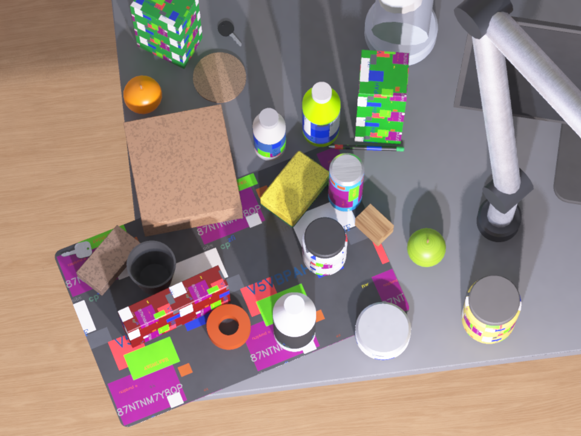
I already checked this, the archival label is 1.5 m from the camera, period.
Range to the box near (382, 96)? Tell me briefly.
3.15 m.
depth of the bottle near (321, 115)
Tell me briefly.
About 3.22 m from the camera.
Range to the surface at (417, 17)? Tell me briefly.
Estimated at 3.25 m.
